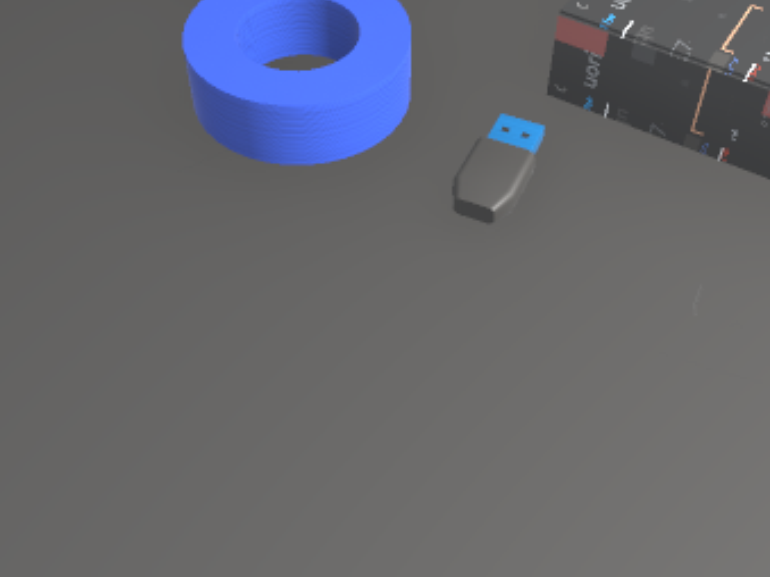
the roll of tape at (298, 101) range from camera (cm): 25.4
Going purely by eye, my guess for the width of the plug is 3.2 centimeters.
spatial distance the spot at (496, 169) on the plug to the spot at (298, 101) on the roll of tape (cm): 5
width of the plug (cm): 1.6
